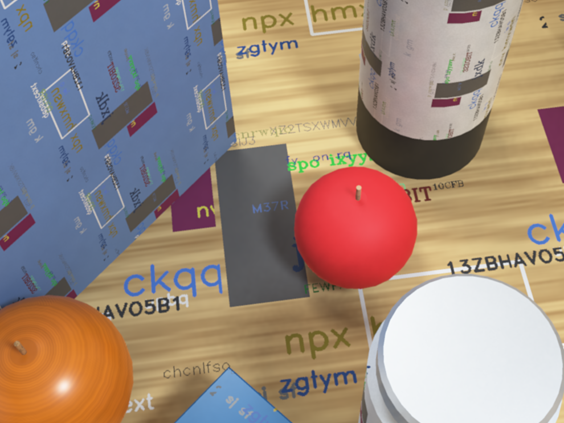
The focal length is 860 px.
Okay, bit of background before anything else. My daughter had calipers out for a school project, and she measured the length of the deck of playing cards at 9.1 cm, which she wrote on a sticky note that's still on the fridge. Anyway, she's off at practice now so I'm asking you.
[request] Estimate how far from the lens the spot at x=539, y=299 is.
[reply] 45.8 cm
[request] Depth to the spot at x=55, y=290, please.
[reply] 44.5 cm
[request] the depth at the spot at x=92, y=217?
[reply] 43.4 cm
